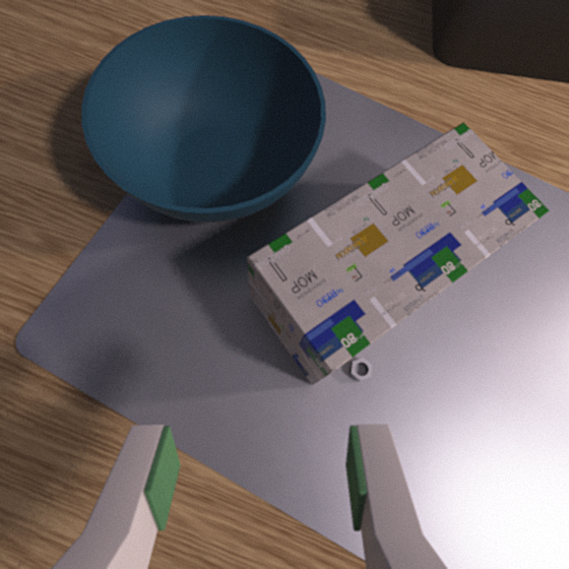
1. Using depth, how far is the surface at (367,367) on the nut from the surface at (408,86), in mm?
About 240 millimeters apart.
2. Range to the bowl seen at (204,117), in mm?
I'd estimate 316 millimeters.
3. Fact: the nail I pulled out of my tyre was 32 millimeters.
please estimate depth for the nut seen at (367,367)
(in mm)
The nut seen at (367,367) sits about 265 millimeters away.
